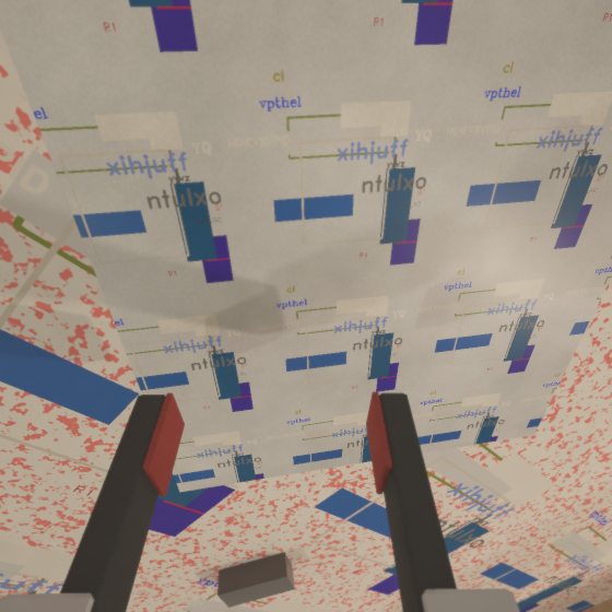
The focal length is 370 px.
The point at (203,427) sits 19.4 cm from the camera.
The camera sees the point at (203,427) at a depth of 19.4 cm.
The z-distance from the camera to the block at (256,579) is 27.2 cm.
